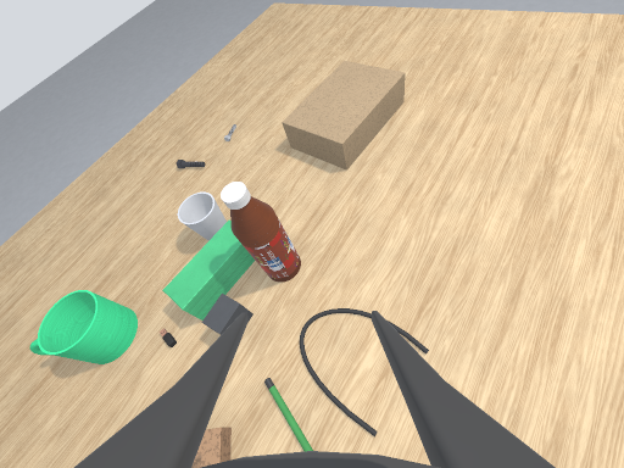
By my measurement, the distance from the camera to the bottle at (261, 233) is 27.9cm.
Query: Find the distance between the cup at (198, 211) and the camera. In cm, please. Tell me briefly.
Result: The depth is 40.9cm.
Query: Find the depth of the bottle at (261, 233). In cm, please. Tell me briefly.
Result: That's 27.9cm.
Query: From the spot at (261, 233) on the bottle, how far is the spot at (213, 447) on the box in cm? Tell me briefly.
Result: Straight line: 19.6cm.
